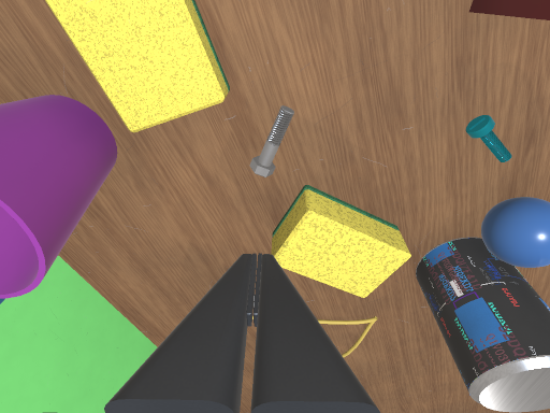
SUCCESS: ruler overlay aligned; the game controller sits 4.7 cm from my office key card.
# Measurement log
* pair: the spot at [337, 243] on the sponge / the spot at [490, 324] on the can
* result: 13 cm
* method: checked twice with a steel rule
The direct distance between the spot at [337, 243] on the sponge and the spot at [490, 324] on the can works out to 13 cm.
